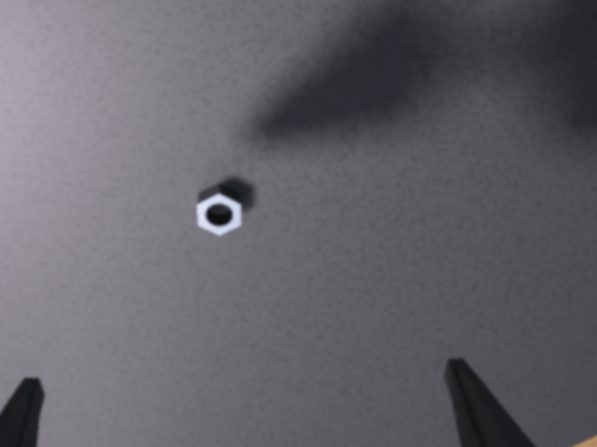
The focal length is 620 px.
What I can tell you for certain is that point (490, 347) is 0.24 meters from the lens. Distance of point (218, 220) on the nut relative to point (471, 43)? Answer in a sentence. The straight-line distance between point (218, 220) on the nut and point (471, 43) is 0.091 meters.
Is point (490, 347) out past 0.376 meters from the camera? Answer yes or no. no
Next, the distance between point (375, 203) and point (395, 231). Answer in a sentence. In the real scene, point (375, 203) and point (395, 231) are separated by 0.014 meters, point to point.
